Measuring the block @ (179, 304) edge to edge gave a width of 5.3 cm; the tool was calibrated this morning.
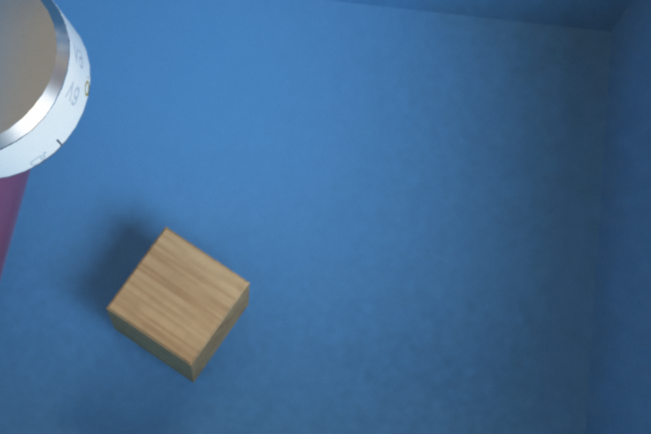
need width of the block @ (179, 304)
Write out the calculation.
True size = 5.3 cm (your figure)
Answer: 5.3 cm
